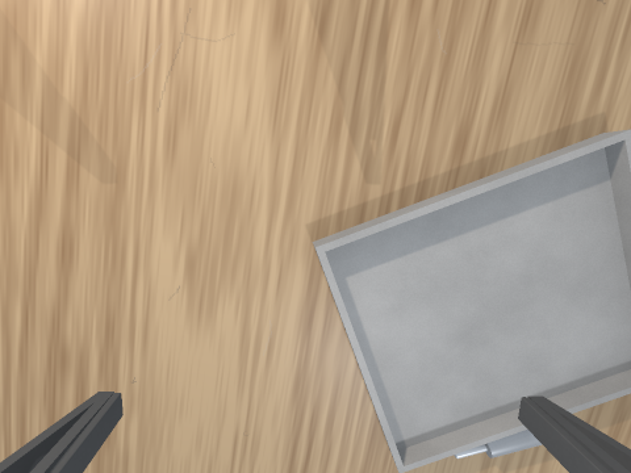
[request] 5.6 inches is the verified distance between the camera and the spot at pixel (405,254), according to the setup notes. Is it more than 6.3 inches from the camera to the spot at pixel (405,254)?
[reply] No.
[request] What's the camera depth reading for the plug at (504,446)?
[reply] 6.2 inches.
